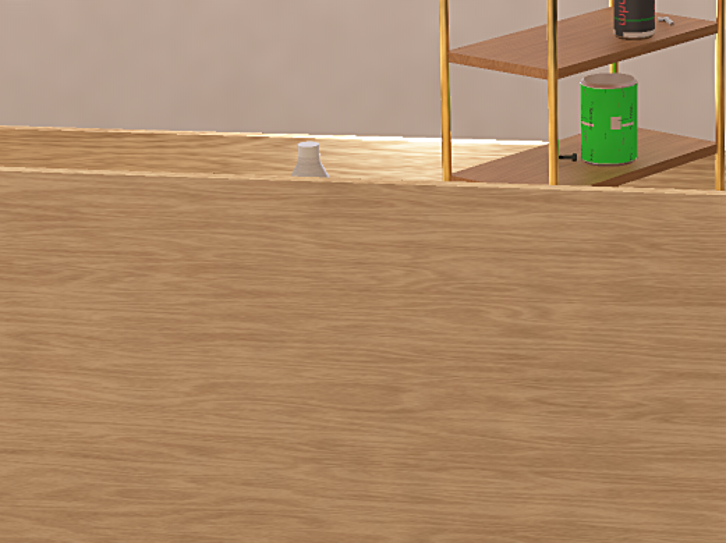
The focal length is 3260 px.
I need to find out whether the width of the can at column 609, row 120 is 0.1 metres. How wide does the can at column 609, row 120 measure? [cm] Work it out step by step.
Depth ≈ 424.3 cm
Edge pixels: (581, 119), (637, 119)
Size in the image = 637 - 581 = 56 px
True size = depth × size in the image / focal length = 424.3 × 56 / 3260 = 7.3 cm
